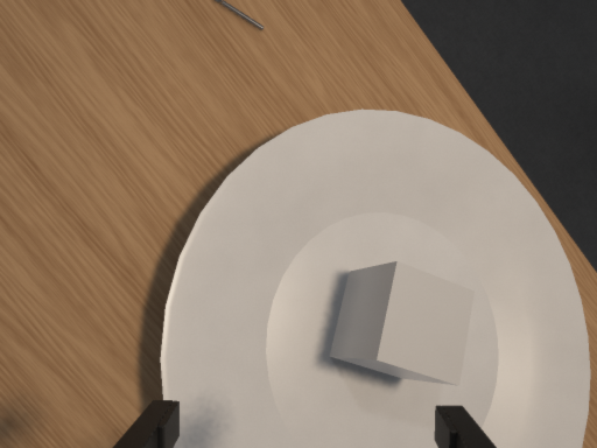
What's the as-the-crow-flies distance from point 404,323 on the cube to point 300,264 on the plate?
roughly 6.5 cm

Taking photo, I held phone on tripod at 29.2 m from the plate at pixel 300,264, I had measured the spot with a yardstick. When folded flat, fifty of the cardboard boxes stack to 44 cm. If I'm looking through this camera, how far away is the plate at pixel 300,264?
That 29.2 m doesn't fit this picture. I'd estimate 29.2 cm.

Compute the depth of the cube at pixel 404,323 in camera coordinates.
roughly 25.6 cm

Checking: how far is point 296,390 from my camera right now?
roughly 27.9 cm

